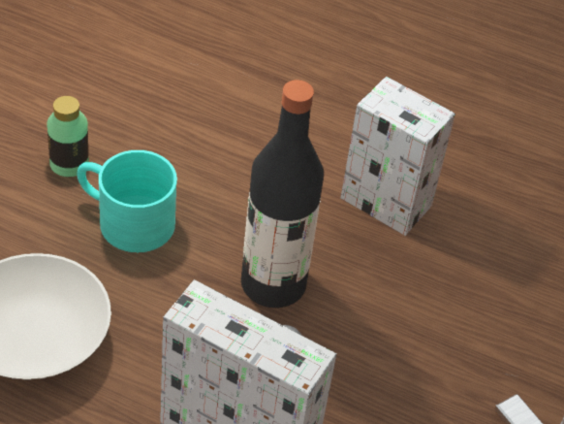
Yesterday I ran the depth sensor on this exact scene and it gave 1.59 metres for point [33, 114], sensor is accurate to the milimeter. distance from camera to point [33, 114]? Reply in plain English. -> From what you told me, 1.59 metres.
